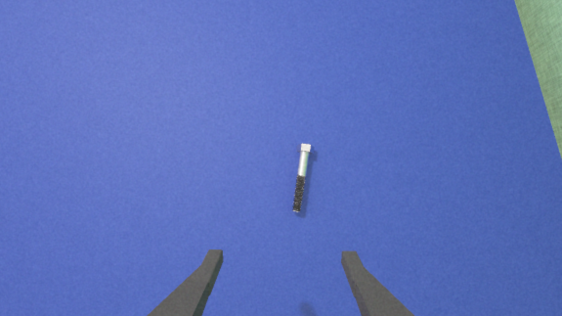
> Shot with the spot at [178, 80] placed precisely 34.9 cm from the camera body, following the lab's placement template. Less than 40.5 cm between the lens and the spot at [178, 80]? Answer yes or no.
Yes
